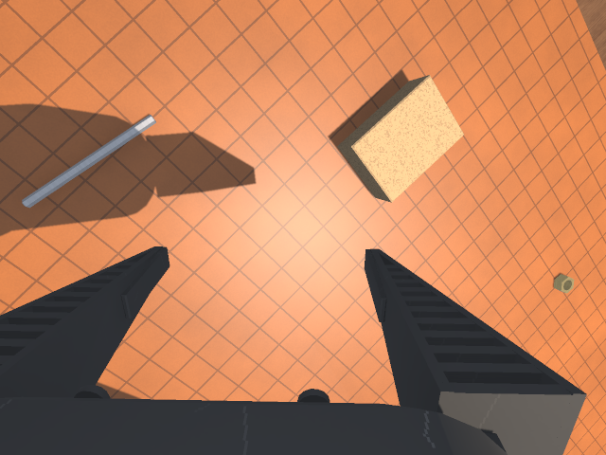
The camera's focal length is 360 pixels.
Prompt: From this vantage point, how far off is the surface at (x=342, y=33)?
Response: 8.1 in

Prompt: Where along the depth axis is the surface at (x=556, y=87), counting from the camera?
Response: 10.1 in

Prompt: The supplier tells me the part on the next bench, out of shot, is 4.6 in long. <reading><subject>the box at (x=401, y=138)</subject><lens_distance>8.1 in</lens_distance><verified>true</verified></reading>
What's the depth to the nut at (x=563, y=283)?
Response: 11.4 in

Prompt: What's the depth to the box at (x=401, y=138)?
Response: 8.1 in

